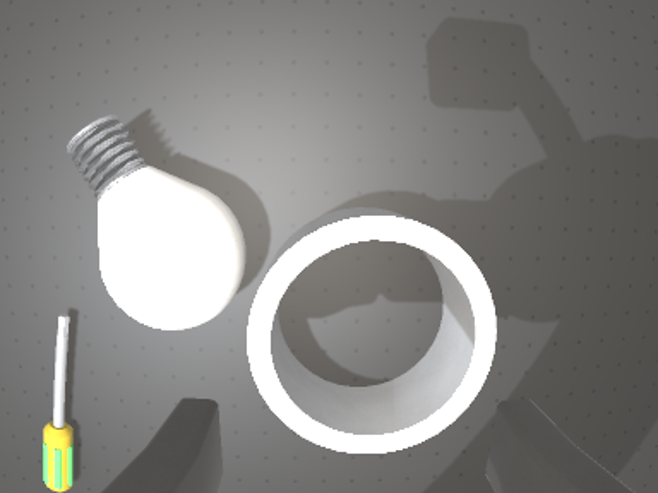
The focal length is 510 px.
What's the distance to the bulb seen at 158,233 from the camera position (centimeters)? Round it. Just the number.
17
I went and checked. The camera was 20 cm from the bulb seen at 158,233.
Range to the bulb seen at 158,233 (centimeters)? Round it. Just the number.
20
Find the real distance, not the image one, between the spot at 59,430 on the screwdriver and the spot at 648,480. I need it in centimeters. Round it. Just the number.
41
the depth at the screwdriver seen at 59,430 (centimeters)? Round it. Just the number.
26
